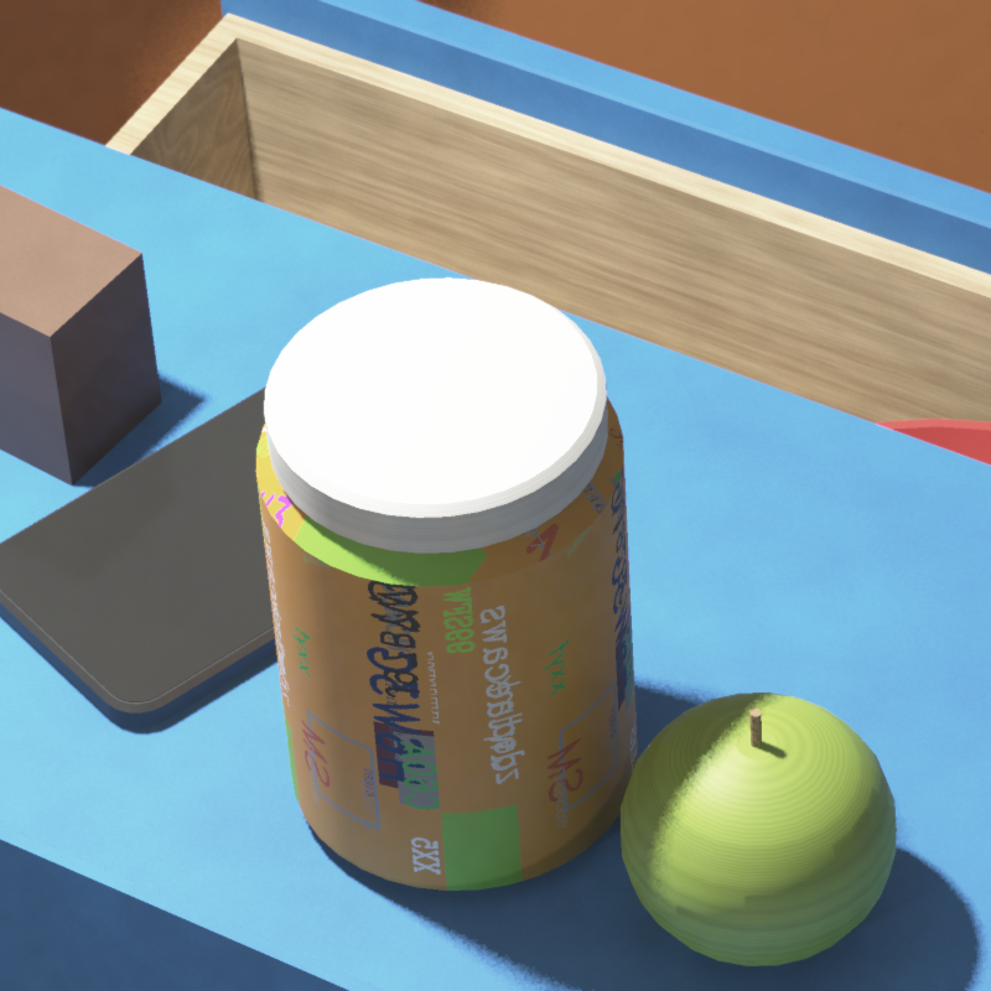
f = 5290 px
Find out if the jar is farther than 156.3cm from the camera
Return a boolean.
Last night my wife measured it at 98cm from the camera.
false
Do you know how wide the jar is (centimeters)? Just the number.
6.8
